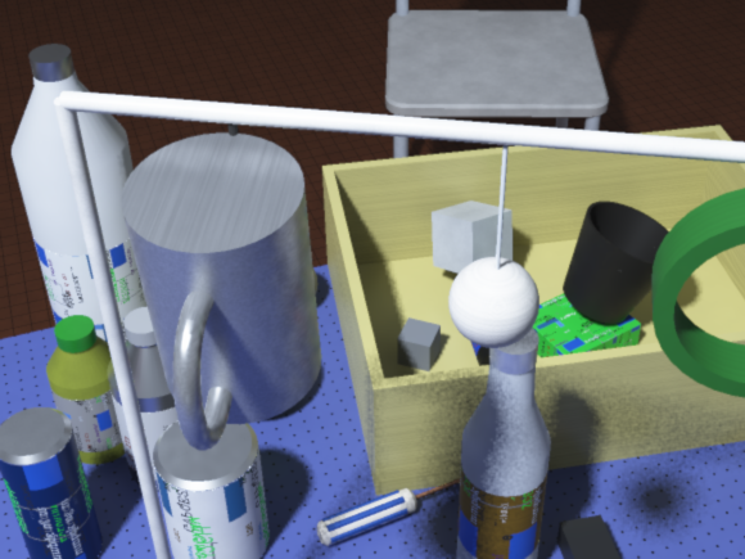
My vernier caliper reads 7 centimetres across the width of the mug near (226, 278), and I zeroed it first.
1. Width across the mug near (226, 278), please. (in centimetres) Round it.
7 centimetres
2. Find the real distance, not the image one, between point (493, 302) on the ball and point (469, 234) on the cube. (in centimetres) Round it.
59 centimetres
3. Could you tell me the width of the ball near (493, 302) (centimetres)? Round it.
4 centimetres
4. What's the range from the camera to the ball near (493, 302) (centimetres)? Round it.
49 centimetres
